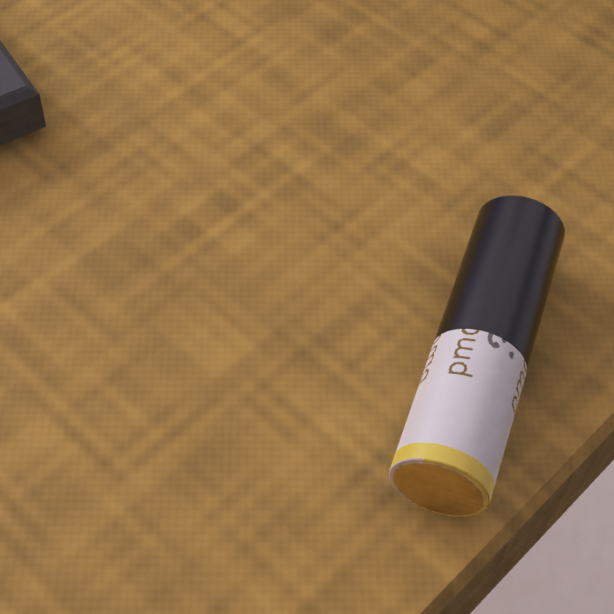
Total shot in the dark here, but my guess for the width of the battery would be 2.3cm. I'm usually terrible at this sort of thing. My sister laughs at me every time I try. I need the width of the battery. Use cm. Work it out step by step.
Depth: about 21.6 cm
Edge pixels: (434, 339), (526, 370)
Span in pixels = sqrt((526 - 434)^2 + (370 - 339)^2) = 97 px
Focal length: about 1160 px
Physical span = depth * span in pixels / focal length = 21.6 * 97 / 1160 = 1.8 cm
